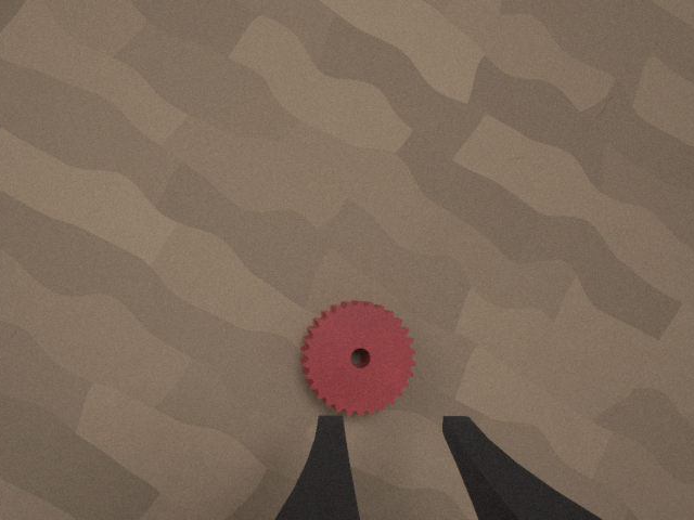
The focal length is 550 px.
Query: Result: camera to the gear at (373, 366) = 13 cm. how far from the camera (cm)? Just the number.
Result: 13
